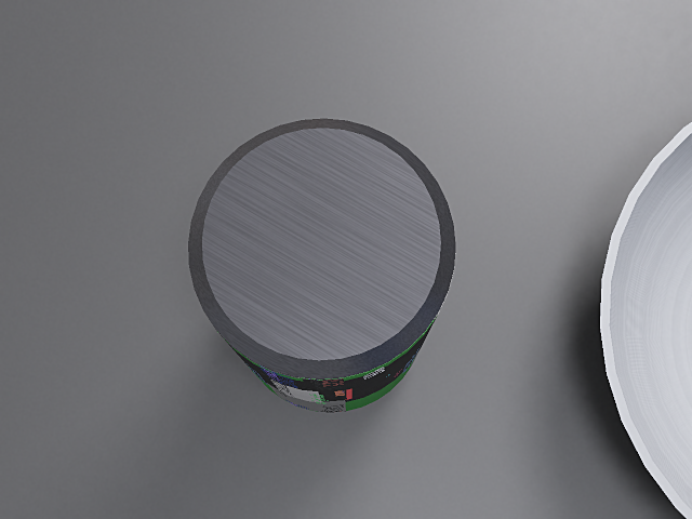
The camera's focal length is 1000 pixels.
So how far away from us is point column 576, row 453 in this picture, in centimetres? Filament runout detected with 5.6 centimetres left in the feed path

approximately 35.1 centimetres

